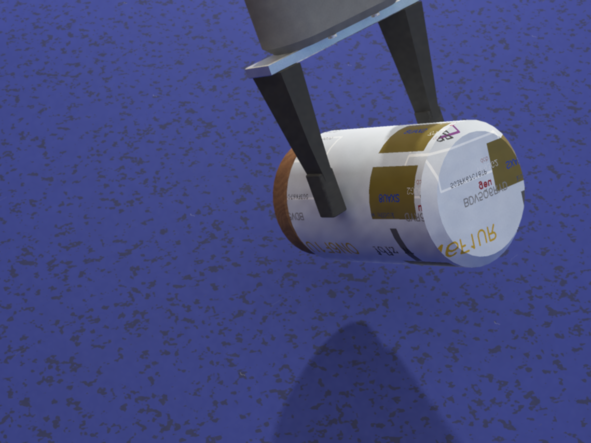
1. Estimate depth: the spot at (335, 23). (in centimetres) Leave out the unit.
65.9
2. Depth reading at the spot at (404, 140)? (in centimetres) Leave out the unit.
66.6
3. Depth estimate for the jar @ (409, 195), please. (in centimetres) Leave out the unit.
64.6
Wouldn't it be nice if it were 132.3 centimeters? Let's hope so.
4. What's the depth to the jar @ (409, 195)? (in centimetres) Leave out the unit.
64.6
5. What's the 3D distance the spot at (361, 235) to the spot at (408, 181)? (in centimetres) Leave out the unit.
5.4
